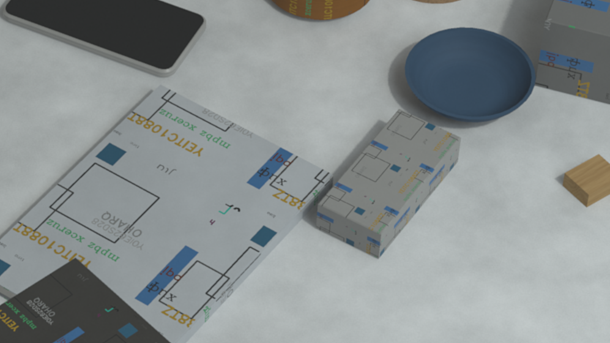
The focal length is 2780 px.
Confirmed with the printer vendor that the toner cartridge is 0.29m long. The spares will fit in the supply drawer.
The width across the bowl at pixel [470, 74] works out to 0.1m.
